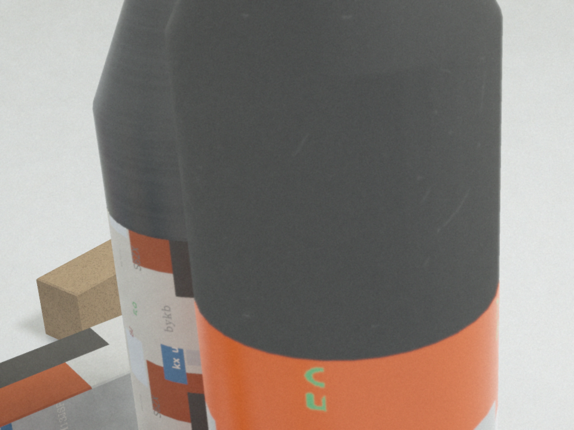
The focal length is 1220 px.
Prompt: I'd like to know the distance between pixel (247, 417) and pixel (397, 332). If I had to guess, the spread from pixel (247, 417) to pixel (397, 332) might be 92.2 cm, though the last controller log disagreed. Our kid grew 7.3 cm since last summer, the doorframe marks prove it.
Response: 5.2 cm

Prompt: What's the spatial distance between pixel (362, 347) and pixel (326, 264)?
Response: 2.6 cm

